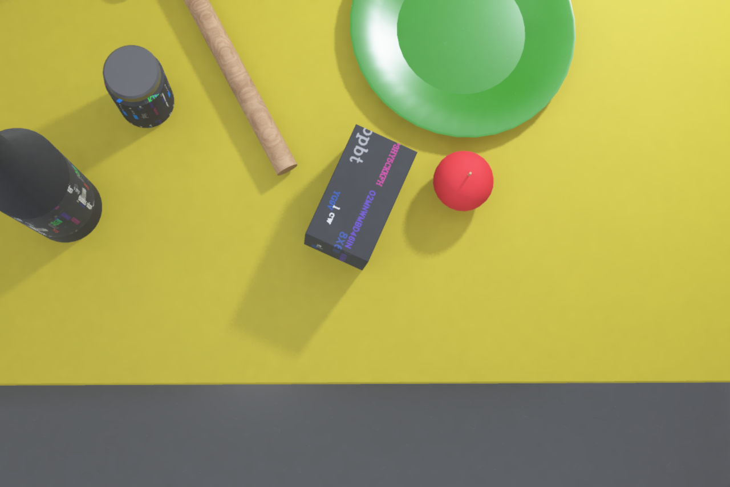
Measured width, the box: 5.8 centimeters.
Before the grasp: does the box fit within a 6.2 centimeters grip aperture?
yes
